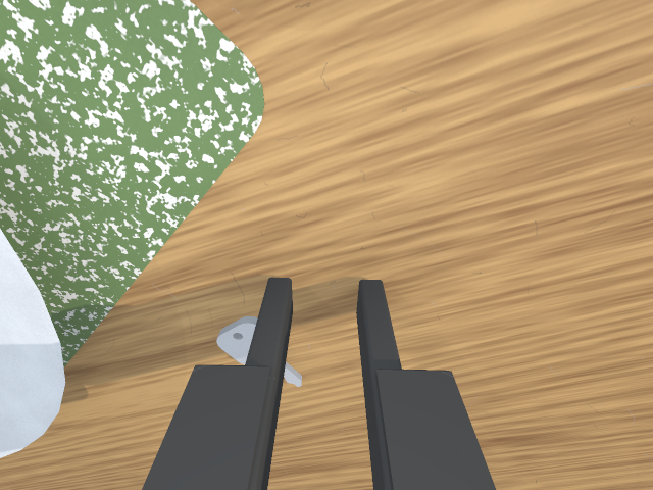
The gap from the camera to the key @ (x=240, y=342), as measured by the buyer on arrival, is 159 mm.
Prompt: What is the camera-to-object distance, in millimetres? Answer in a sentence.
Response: The key @ (x=240, y=342) is at a depth of 159 mm.

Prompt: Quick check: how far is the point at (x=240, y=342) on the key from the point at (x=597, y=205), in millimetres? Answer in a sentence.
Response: The 3D distance between the point at (x=240, y=342) on the key and the point at (x=597, y=205) comes to 162 mm.

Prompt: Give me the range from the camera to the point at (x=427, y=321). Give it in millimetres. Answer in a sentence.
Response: The camera sees the point at (x=427, y=321) at a depth of 155 mm.

